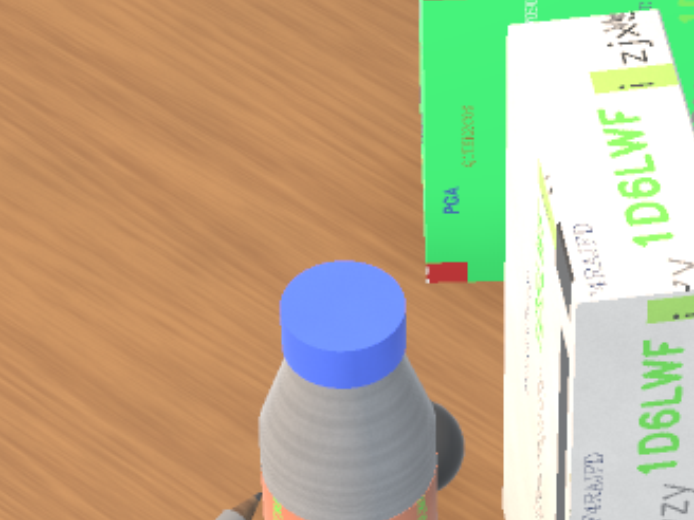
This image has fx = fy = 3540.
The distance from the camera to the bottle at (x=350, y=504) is 33.9 in.
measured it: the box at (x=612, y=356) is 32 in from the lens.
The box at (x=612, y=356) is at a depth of 32 in.
